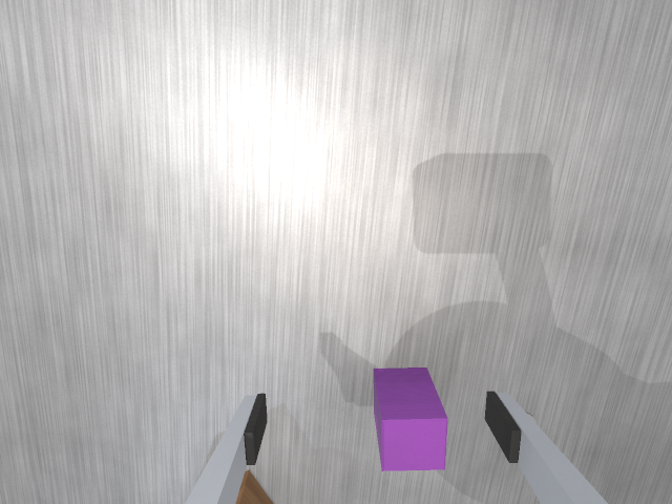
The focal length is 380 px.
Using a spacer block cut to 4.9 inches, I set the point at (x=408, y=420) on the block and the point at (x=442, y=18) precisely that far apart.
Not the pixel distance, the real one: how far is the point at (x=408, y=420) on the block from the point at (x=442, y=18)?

I'll go with the given 4.9 inches.

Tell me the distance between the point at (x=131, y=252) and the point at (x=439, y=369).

I get 4.8 inches.

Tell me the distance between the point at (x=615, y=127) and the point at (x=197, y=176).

It comes to 5.5 inches.

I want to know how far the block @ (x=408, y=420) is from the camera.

The depth is 4.7 inches.

